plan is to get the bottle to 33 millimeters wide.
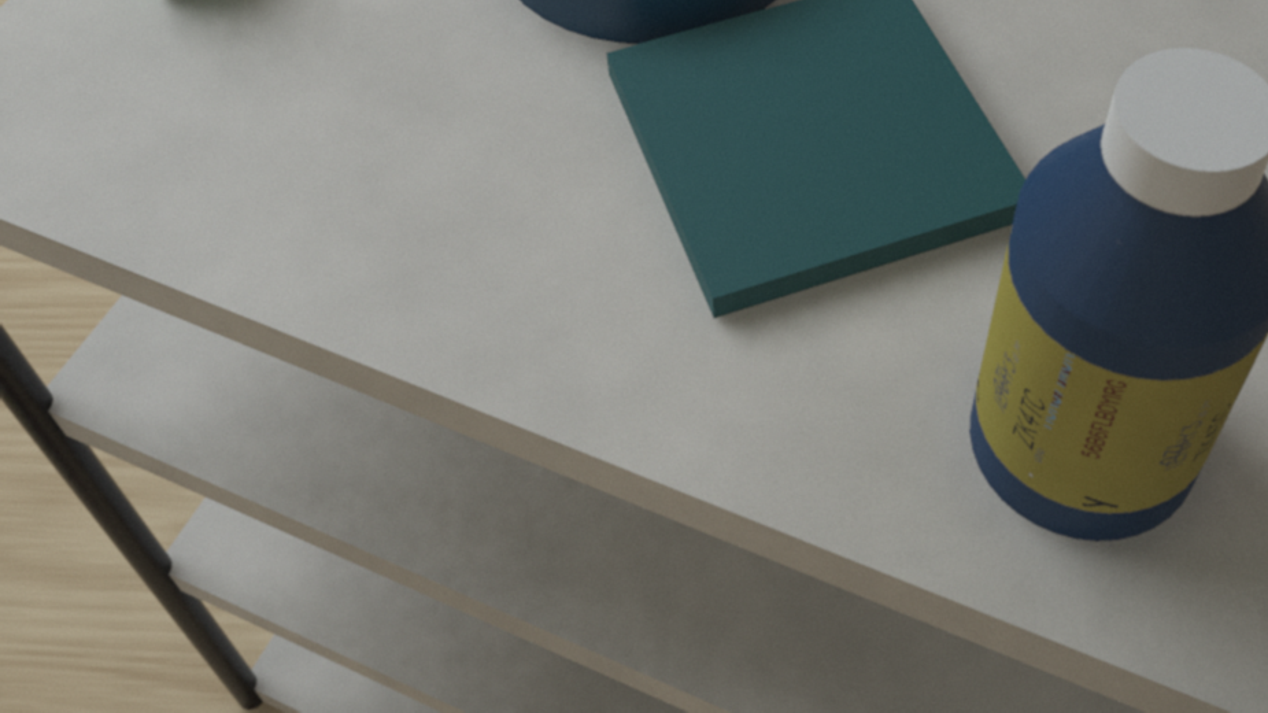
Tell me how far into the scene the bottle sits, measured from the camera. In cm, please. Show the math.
Real span ≈ 5.4 cm
Edge pixels: (1010, 233), (1259, 351)
Apparent span = sqrt((1259 - 1010)^2 + (351 - 233)^2) = 276 px
Focal length ≈ 1500 px
Distance = focal length * real span / apparent span = 1500 * 5.4 / 276 = 29.3 cm
